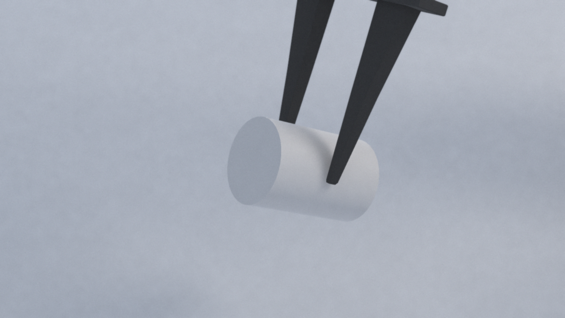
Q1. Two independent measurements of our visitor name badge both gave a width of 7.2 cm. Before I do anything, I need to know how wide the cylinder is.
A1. 4.6 cm.

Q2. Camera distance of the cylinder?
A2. 51.8 cm.

